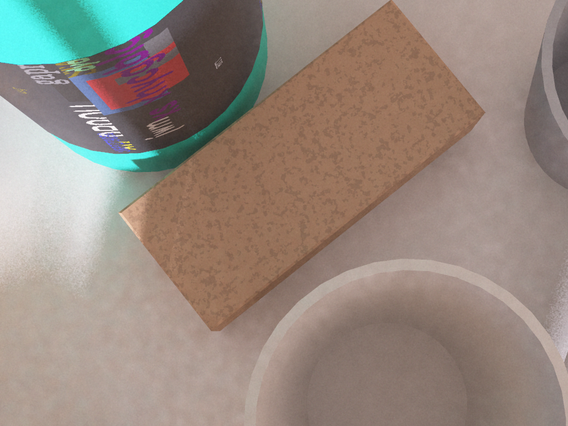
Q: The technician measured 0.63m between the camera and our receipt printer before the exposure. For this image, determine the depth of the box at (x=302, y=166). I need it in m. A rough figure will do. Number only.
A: 0.35
